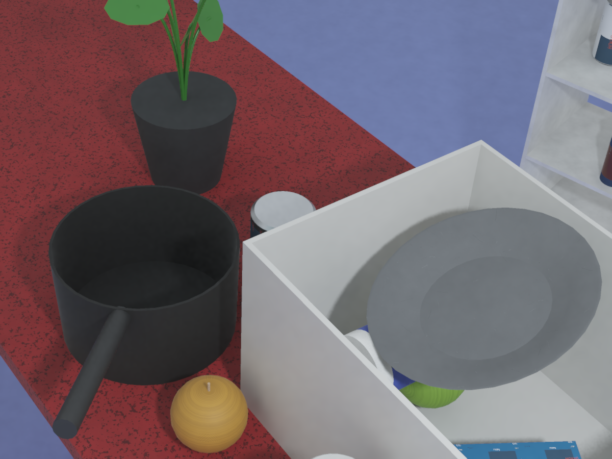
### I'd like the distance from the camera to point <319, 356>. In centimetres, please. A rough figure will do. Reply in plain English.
Point <319, 356> has a depth from the camera of 88 centimeters.

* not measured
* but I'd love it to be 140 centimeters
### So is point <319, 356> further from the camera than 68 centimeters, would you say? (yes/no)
Yes.

